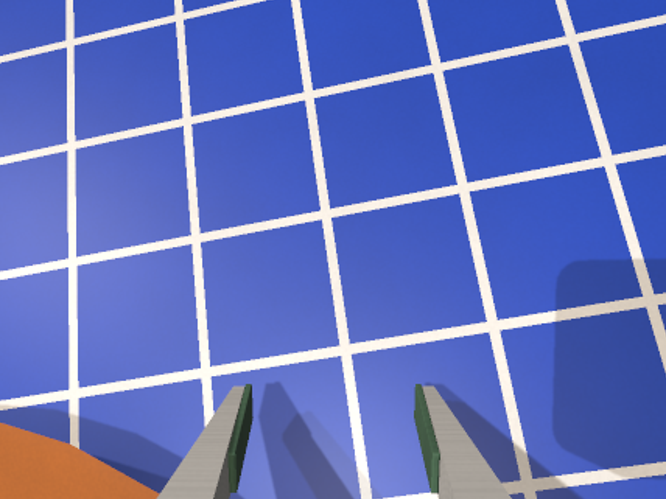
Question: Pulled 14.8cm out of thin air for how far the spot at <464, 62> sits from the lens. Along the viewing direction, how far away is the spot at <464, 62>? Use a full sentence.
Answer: Seen from the camera, the spot at <464, 62> lies at a depth of 16.5cm.

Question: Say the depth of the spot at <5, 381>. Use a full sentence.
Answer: Seen from the camera, the spot at <5, 381> lies at a depth of 16.1cm.

